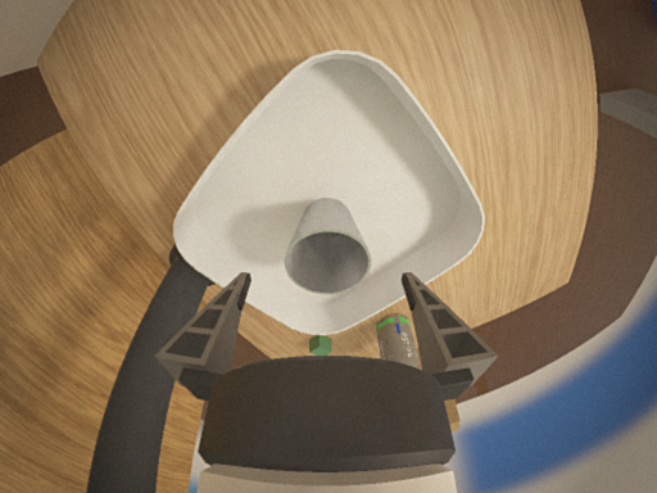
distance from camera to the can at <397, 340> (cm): 40.6
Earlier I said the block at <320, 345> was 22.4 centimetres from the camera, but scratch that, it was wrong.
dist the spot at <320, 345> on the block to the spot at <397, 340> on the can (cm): 14.9
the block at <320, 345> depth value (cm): 46.7
